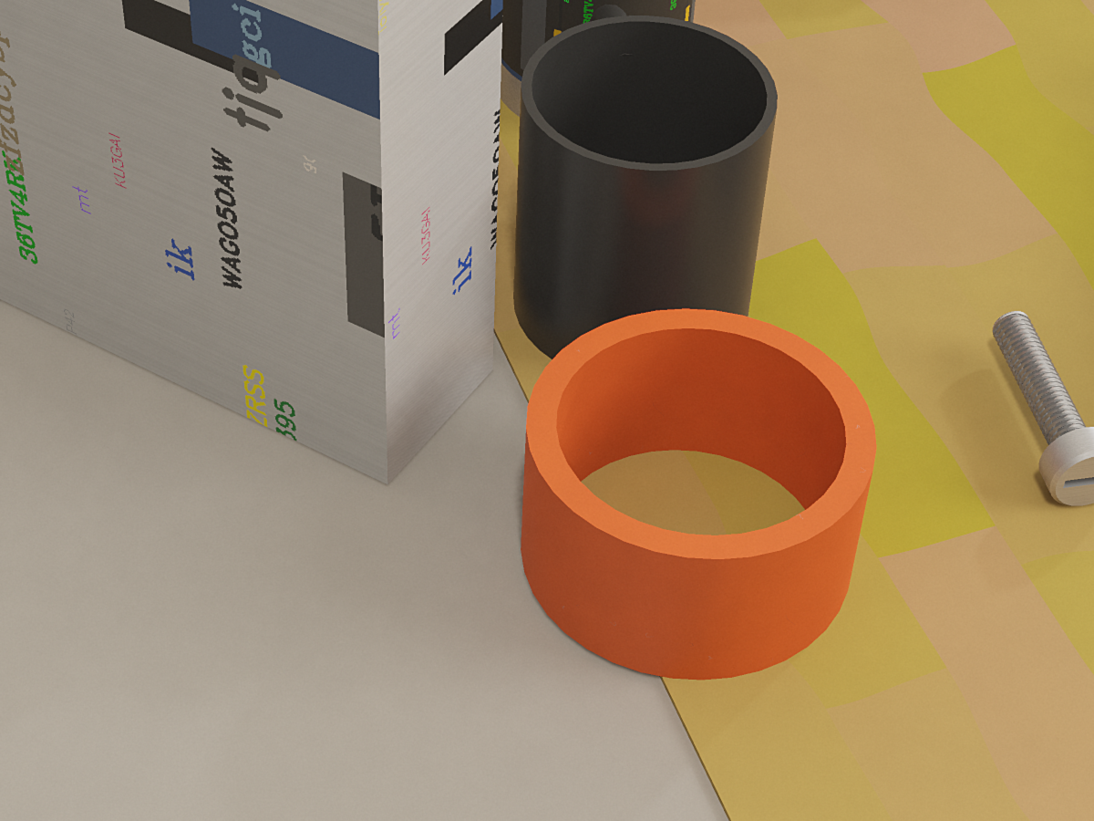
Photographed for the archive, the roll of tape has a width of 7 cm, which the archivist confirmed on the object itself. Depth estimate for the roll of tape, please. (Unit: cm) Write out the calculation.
Physical span ≈ 7.0 cm (your figure)
Endpoints: (524, 460), (860, 527)
Span in pixels = √((860 - 524)² + (527 - 460)²) = 343 px
Focal length ≈ 2180 px
Distance = focal length · physical span / span in pixels = 2180 · 7.0 / 343 = 44.5 cm
